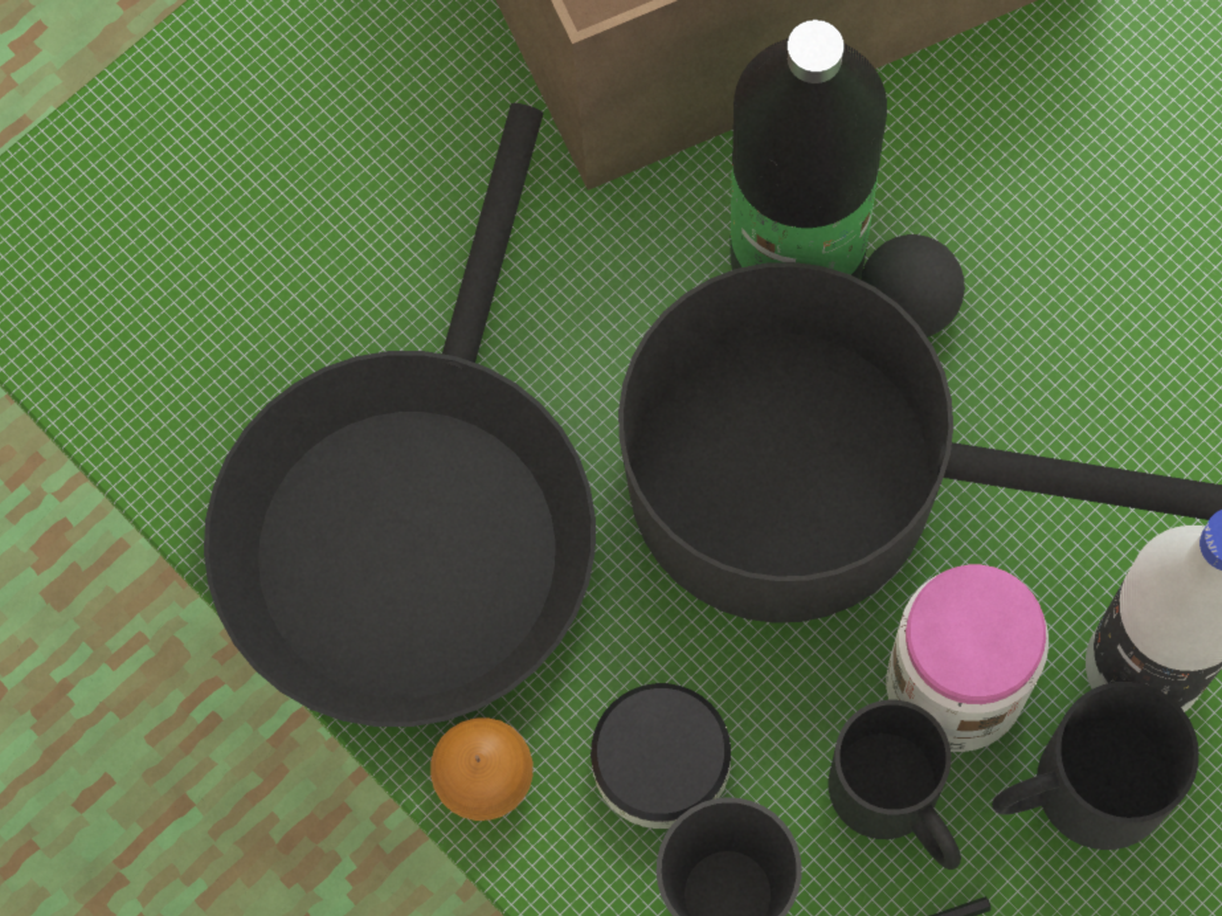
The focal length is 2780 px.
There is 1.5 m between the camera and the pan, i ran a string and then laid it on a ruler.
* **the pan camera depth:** 1.5 m
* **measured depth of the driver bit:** 1.4 m
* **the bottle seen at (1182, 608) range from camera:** 1.3 m
